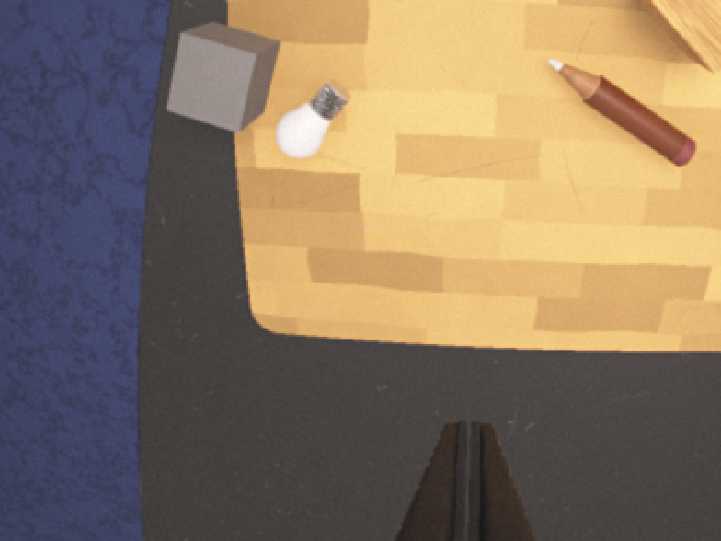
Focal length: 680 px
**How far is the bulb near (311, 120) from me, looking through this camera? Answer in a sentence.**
It's 35.4 cm away.

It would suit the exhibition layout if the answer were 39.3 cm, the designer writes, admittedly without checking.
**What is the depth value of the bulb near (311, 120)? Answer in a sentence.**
The camera is 35.4 cm from the bulb near (311, 120).

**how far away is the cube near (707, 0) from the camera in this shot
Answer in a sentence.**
Its depth is about 26.4 cm.

